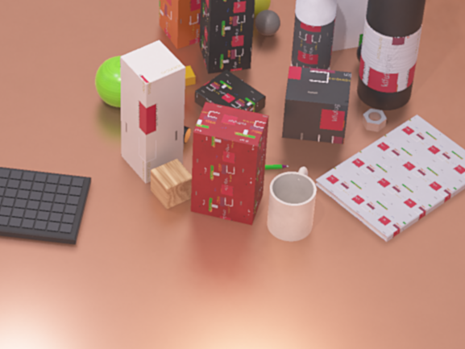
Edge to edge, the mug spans 0.06 m.
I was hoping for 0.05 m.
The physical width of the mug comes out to 0.06 m.
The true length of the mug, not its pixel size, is 0.1 m.
